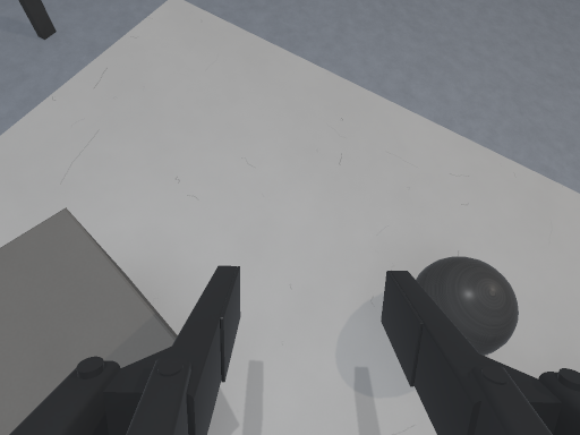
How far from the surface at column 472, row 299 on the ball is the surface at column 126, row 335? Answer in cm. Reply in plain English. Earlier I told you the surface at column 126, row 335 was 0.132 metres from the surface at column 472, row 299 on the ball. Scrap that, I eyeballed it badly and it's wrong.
Measured in 3D, the distance from the surface at column 472, row 299 on the ball to the surface at column 126, row 335 is 16.1 centimeters.

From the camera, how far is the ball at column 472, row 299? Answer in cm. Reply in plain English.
The range from the camera to the ball at column 472, row 299 is 18.3 centimeters.

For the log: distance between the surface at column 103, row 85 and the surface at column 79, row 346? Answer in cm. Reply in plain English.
The surface at column 103, row 85 and the surface at column 79, row 346 are 22.8 centimeters apart.

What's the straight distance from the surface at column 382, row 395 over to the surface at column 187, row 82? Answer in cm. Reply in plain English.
In the real scene, the surface at column 382, row 395 and the surface at column 187, row 82 are separated by 26.7 centimeters, point to point.

